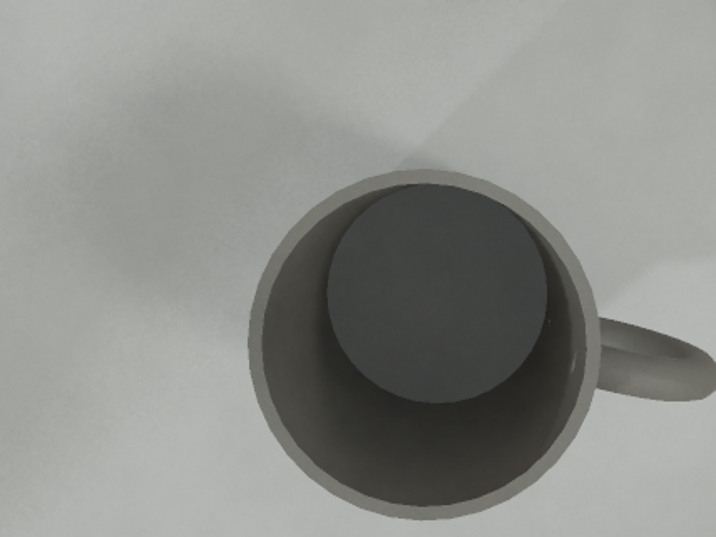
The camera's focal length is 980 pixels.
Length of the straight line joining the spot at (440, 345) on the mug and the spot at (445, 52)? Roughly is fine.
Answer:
They're about 9 cm apart.
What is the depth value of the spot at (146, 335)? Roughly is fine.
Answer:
The spot at (146, 335) sits about 32 cm away.
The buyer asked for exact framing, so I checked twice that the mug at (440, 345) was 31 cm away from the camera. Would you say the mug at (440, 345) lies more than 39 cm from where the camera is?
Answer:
no
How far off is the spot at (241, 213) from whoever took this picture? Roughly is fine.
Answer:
Depth: 32 cm.
